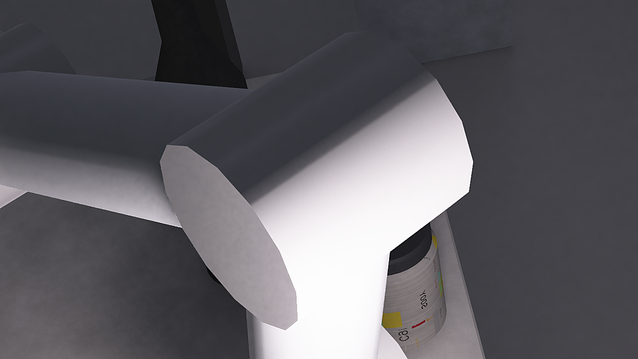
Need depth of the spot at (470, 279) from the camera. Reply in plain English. Its depth is about 2193 mm.
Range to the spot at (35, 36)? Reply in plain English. That's 669 mm.
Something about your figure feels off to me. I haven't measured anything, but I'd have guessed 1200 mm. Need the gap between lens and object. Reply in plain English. It's 669 mm away.
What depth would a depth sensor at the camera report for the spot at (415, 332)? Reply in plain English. It's 859 mm away.
